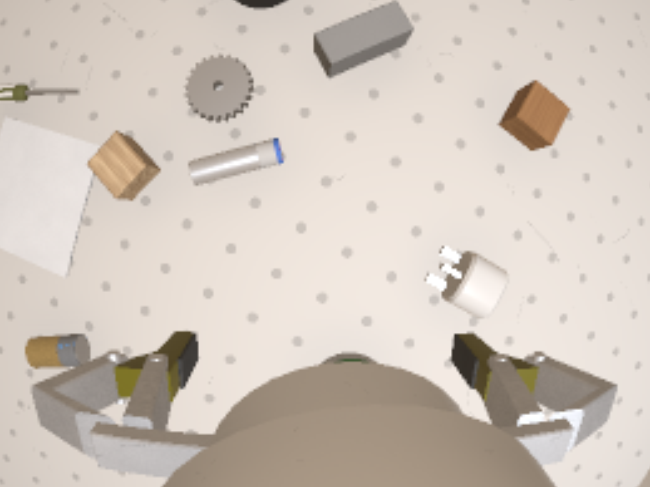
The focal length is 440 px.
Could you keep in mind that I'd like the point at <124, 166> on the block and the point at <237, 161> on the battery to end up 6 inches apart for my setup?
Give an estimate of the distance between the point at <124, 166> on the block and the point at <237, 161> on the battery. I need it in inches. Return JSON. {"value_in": 3}
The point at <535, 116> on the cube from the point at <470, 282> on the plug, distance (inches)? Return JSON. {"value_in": 5}
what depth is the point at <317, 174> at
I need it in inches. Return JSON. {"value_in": 12}
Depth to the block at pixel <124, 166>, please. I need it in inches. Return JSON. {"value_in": 11}
